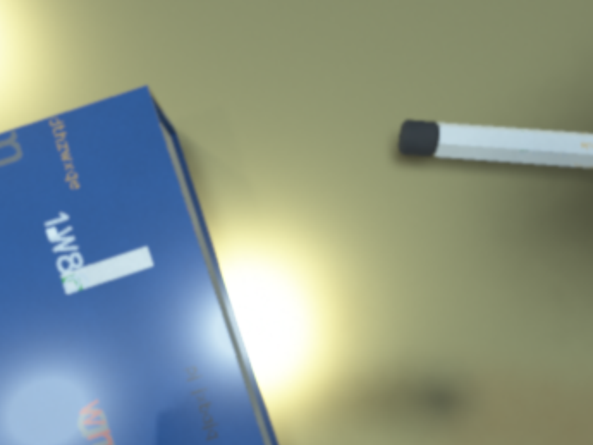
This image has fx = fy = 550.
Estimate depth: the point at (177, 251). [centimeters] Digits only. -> 12.7
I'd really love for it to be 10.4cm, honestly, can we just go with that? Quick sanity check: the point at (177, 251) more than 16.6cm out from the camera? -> nope
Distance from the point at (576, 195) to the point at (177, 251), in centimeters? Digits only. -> 11.5
